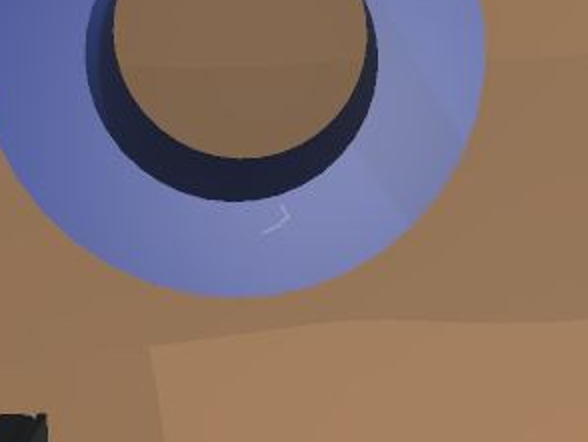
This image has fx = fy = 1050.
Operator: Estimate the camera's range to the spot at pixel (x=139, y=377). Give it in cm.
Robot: 14.8
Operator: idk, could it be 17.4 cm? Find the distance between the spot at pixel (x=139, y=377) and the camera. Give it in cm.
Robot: 14.8
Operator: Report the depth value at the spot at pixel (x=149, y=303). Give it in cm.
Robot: 14.5
